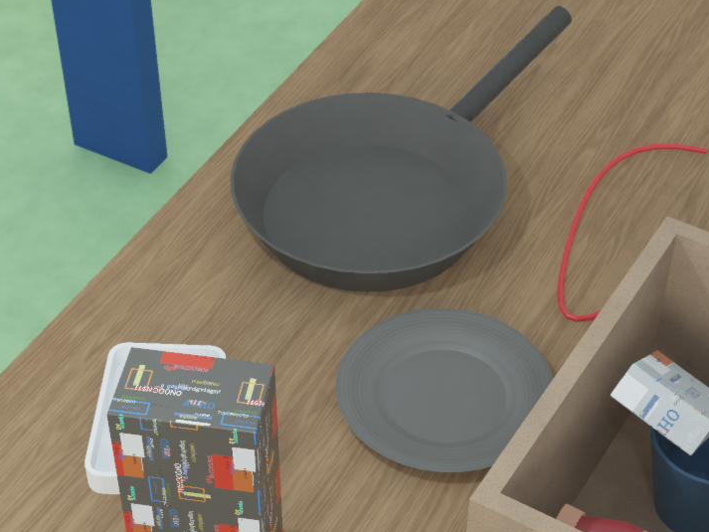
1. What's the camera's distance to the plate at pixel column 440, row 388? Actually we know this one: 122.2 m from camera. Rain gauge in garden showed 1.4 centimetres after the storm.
Roughly 122.2 centimetres. The 122.2 m figure must have the wrong number or unit.
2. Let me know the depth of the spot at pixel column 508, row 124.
around 146.8 centimetres
